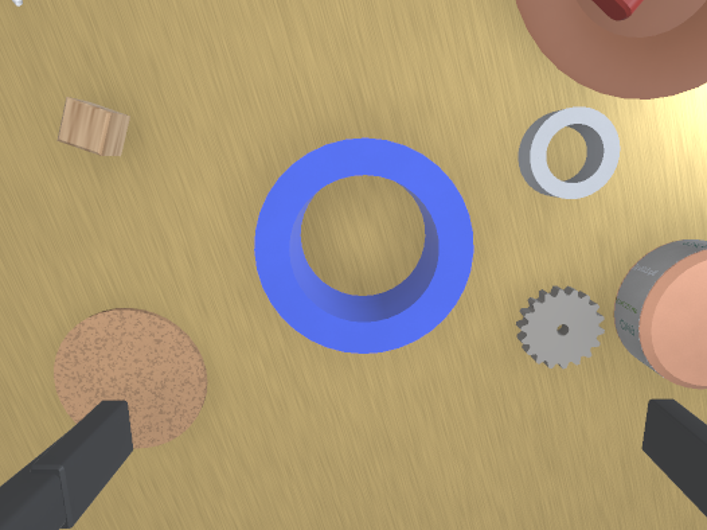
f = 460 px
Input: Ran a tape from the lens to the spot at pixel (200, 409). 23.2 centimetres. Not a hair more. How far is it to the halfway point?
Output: 11.6 centimetres.
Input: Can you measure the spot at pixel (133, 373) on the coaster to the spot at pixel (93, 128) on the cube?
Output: 11.5 centimetres.
